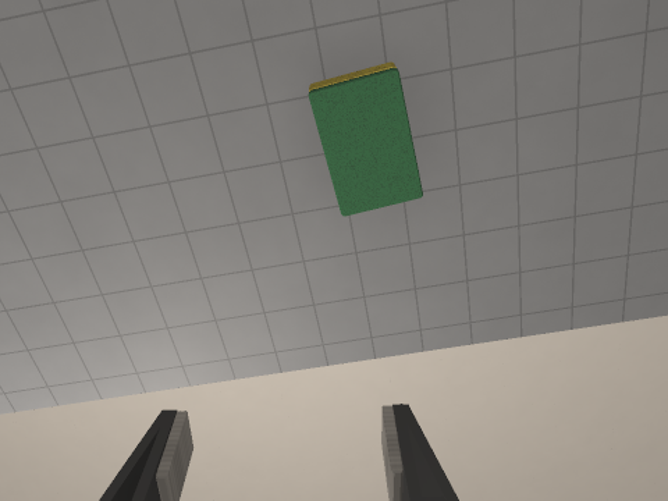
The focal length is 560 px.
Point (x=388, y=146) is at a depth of 38.4 cm.
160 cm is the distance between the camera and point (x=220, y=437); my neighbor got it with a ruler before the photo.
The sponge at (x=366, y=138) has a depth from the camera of 39.2 cm.
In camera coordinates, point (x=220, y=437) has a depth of 160 cm.
